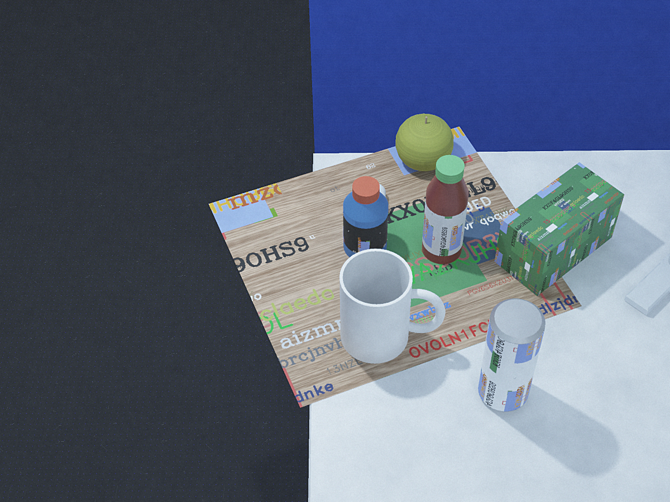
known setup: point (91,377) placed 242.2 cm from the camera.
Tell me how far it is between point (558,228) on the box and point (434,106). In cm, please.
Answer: 75.9 centimetres
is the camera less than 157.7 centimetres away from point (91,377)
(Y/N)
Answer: N
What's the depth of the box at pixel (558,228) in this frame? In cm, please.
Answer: 148.8 centimetres
